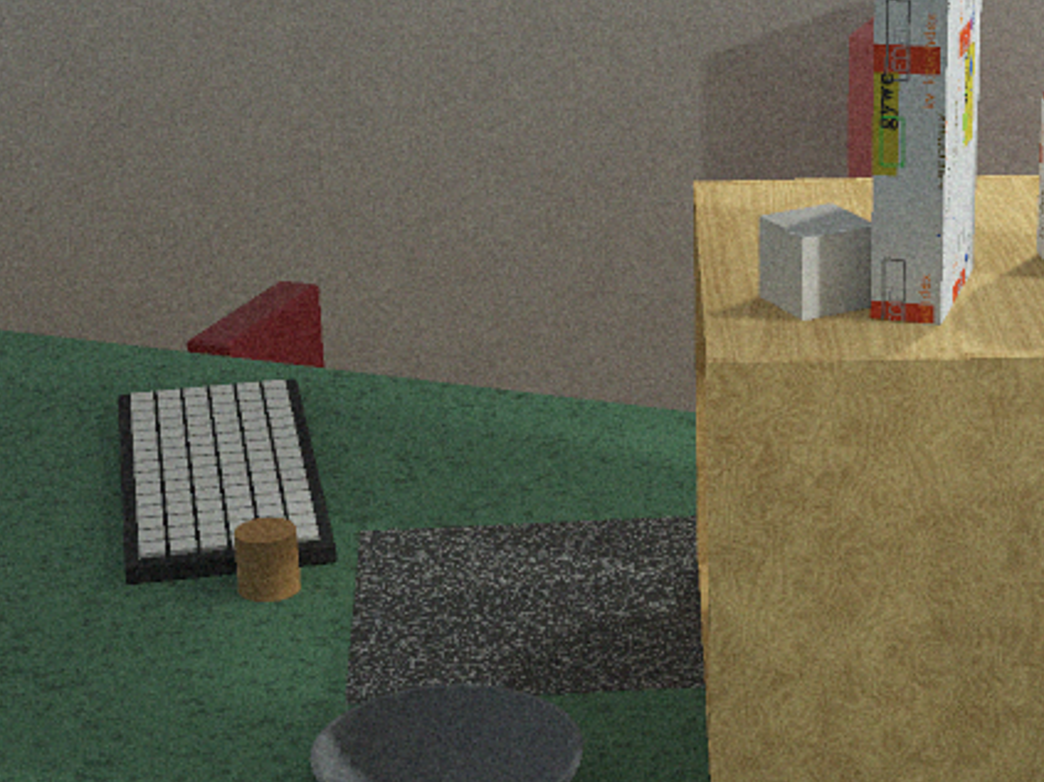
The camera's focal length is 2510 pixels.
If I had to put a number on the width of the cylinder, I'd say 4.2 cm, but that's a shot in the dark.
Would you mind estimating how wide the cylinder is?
Looks like 3.6 cm.

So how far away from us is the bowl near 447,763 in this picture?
Depth: 132.5 cm.

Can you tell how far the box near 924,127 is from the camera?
Around 119.6 cm.

